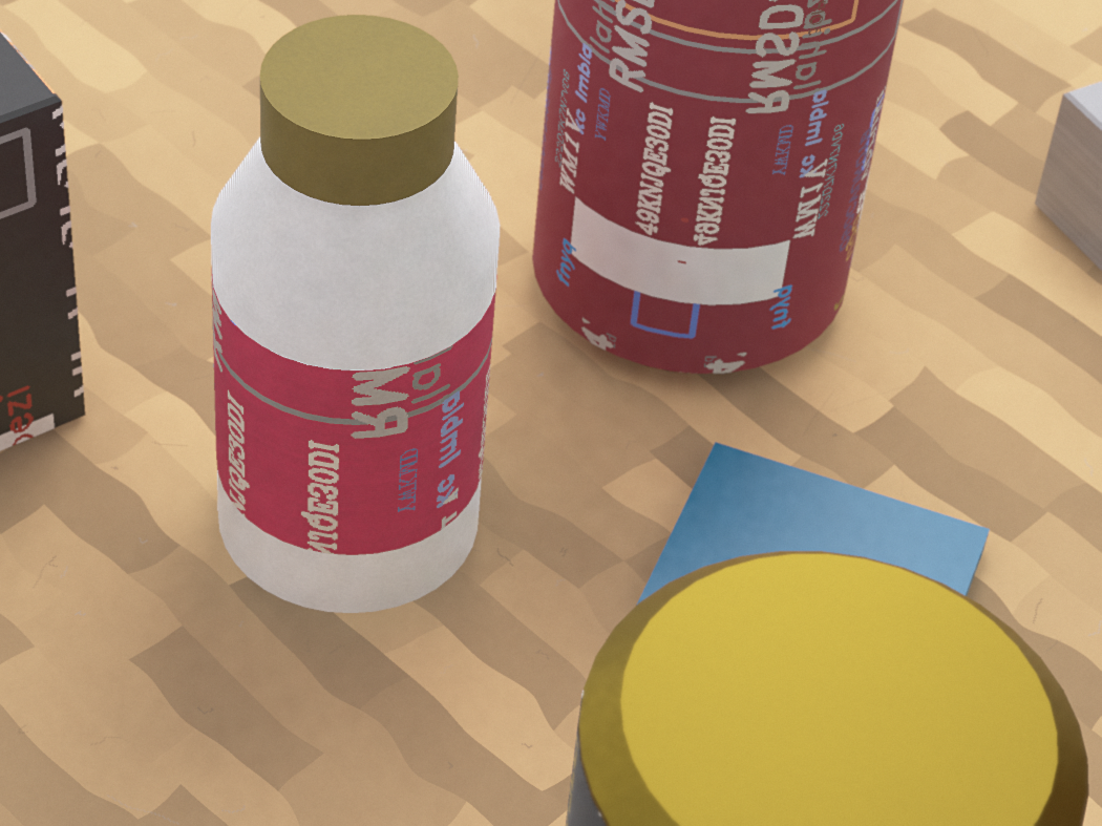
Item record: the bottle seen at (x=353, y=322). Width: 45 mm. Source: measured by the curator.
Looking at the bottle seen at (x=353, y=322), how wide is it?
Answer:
45 mm
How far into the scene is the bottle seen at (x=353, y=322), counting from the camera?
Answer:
420 mm
